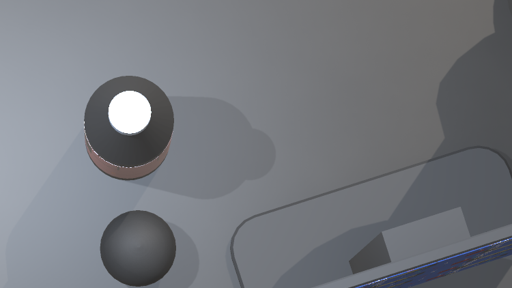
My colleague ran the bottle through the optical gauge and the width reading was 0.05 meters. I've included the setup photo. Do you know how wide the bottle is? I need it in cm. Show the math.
True size = 5.0 cm (given)
No estimate is needed, so the answer is 5.0 cm.
